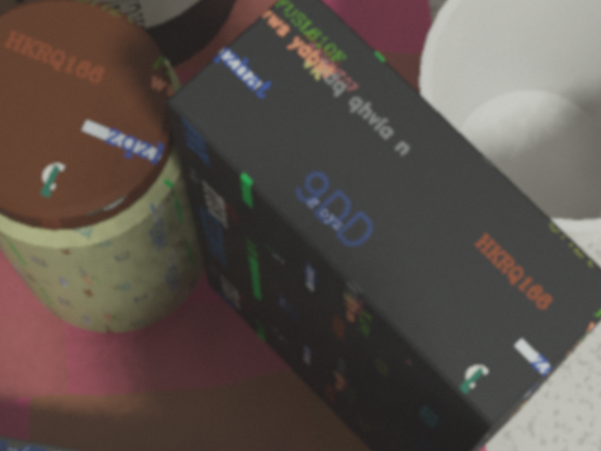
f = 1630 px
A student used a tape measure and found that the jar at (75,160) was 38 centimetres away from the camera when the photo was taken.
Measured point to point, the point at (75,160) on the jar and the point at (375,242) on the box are 8.5 centimetres apart.
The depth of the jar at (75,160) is 38 centimetres.
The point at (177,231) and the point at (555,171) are 14.1 centimetres apart.
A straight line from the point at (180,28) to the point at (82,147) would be 12.7 centimetres long.
